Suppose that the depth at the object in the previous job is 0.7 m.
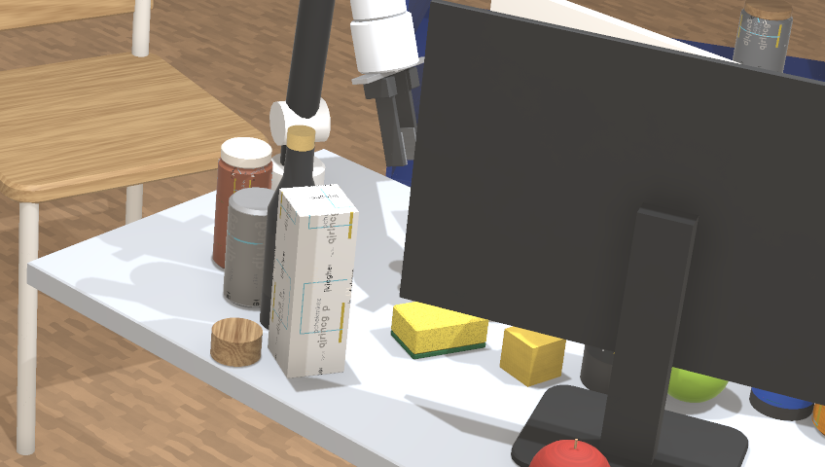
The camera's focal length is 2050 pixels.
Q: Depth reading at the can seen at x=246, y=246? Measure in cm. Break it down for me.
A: True span ≈ 13.2 cm
Edges: (238, 305), (252, 188)
Span in pixels = √((252 − 238)² + (305 − 188)²) = 118 px
Distance from the camera = focal length × true span ÷ span in pixels = 2050 × 13.2 ÷ 118 = 229.3 cm
